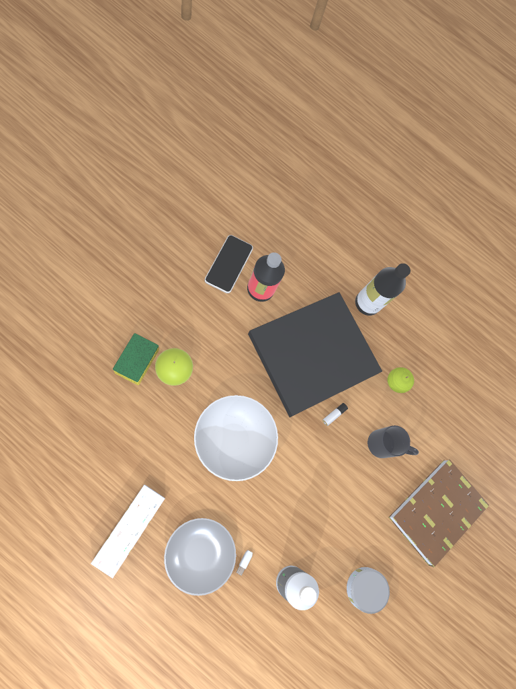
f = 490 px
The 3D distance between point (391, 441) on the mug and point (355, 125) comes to 88.2 centimetres.
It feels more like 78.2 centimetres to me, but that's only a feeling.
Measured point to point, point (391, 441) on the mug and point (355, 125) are 88.2 centimetres apart.
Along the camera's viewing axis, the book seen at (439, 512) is 110.2 centimetres out.
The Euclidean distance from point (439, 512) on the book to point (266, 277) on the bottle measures 65.2 centimetres.
